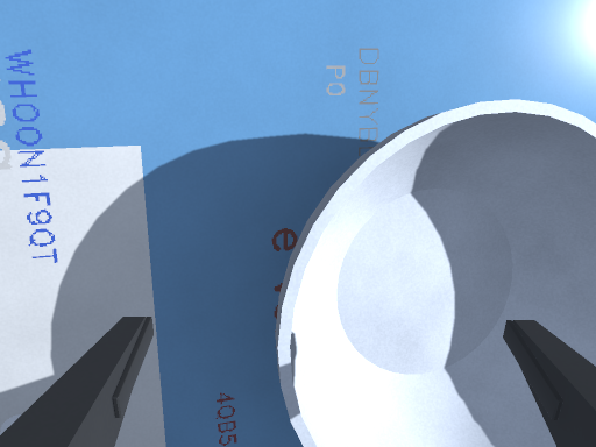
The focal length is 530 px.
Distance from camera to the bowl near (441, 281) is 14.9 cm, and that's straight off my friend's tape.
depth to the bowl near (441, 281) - 14.9 cm
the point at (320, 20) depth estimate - 12.8 cm
